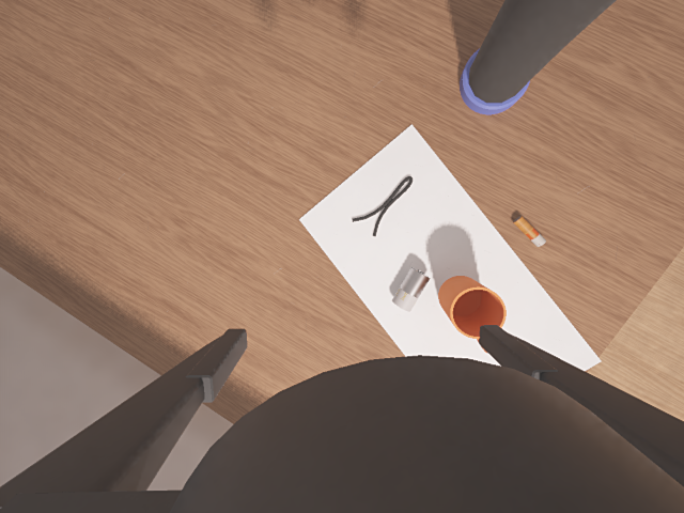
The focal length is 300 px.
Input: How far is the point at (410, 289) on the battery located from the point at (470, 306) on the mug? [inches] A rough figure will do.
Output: 4
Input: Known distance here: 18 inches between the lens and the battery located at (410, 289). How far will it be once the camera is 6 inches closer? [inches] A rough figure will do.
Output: 12
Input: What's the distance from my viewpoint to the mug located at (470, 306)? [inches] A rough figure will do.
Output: 19
